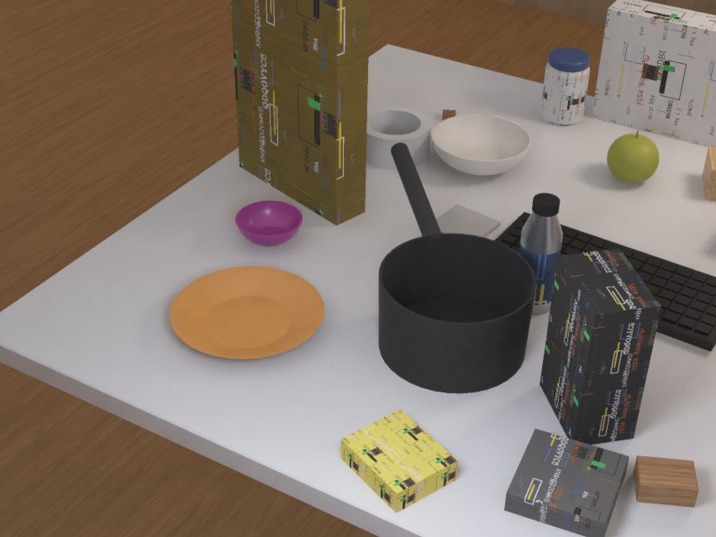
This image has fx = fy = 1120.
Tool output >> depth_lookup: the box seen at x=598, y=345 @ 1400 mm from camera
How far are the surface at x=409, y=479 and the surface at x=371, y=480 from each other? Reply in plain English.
The direct distance between the surface at x=409, y=479 and the surface at x=371, y=480 works out to 56 mm.
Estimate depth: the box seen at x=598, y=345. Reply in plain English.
The depth of the box seen at x=598, y=345 is 1400 mm.
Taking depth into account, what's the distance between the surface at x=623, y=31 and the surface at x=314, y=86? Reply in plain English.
Going straight from the surface at x=623, y=31 to the surface at x=314, y=86 covers 694 mm.
